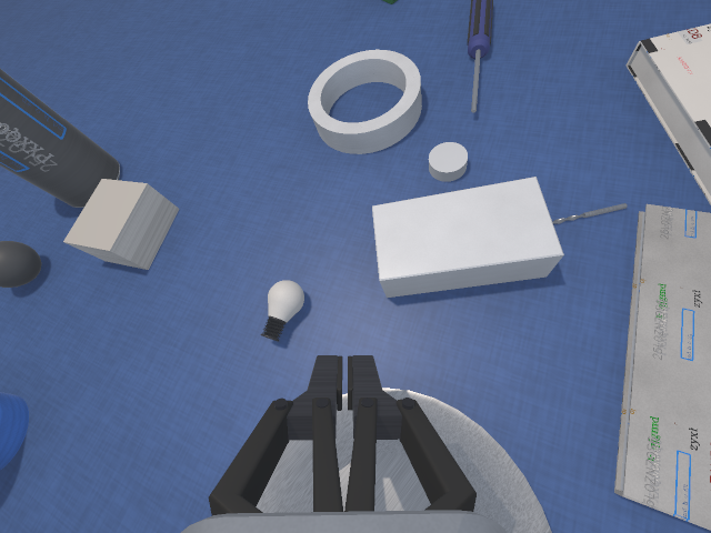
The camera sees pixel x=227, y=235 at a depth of 11.5 in.
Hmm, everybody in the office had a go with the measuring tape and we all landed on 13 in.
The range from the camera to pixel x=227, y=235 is 13 in.
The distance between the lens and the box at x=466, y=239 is 9.1 in.
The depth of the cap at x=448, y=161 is 11.5 in.
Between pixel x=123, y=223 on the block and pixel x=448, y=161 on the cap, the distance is 11.6 in.
